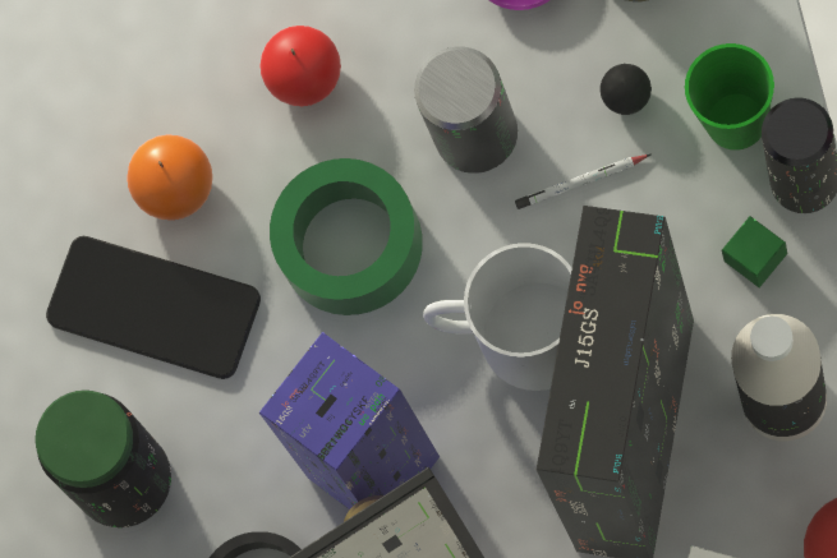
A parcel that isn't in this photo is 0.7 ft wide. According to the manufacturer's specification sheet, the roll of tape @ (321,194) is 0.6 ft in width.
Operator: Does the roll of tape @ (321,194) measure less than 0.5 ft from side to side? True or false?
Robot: false
